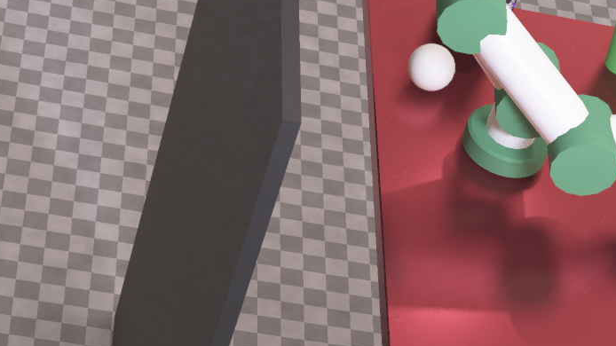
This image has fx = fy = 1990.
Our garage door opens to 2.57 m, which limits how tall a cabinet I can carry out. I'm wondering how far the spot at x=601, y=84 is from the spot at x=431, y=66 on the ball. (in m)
It's about 0.3 m.
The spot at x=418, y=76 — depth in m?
2.79 m.
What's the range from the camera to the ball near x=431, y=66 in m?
It's 2.77 m away.
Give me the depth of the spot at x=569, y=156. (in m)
About 2.57 m.
